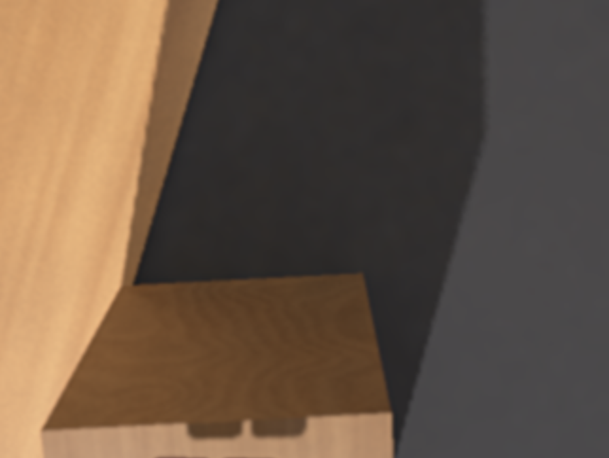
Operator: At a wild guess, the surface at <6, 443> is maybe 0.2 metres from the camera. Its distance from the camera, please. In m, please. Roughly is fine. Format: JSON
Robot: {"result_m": 0.18}
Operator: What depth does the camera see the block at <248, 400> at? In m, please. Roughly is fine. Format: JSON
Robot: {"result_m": 0.12}
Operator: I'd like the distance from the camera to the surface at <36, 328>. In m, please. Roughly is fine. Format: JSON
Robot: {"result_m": 0.17}
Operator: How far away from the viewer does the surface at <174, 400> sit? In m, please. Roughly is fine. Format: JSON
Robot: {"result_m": 0.12}
